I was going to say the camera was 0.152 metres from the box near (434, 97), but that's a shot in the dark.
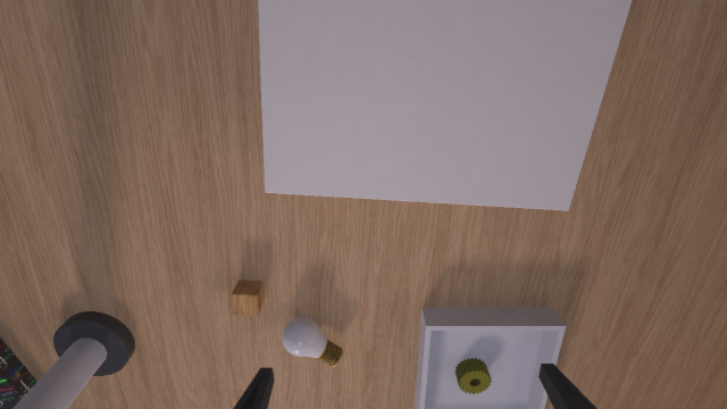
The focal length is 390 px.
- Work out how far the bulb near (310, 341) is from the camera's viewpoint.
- 0.453 metres.
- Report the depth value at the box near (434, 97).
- 0.291 metres.
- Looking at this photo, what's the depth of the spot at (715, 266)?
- 0.462 metres.
